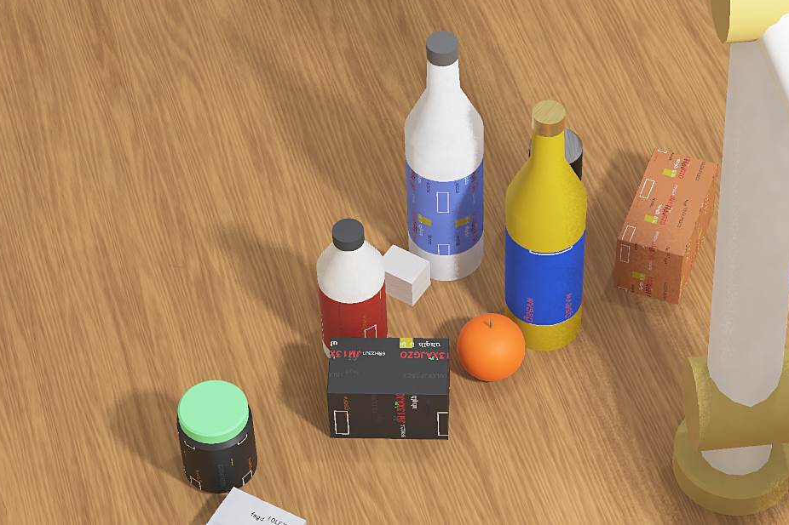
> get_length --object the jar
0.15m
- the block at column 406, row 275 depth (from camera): 3.25m
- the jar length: 0.15m
